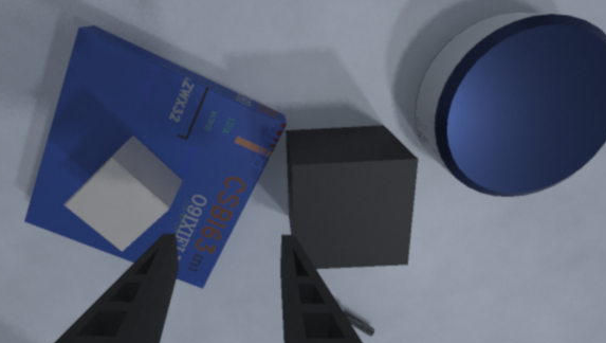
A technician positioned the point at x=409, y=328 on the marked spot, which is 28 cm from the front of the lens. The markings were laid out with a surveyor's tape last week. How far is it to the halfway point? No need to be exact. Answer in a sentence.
It works out to 14 cm.
